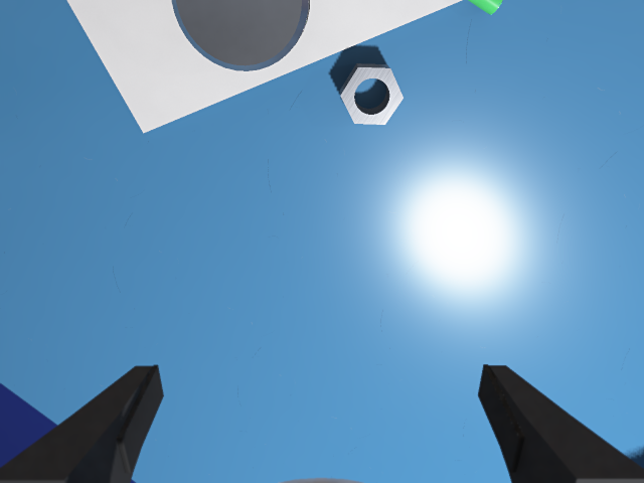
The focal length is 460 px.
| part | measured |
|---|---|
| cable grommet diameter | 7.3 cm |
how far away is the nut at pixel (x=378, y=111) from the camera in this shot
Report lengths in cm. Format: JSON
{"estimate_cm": 33.1}
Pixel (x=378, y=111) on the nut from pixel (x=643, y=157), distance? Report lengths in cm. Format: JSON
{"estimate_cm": 21.6}
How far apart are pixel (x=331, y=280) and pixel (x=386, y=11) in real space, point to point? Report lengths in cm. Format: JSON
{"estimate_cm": 22.2}
